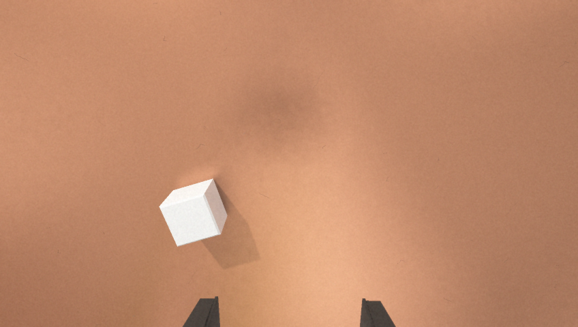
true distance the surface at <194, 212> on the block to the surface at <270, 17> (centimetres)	14.4
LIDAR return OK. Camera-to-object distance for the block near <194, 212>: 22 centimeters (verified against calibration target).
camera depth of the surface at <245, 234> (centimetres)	26.3
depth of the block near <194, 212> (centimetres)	22
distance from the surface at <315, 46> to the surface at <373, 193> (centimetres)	12.3
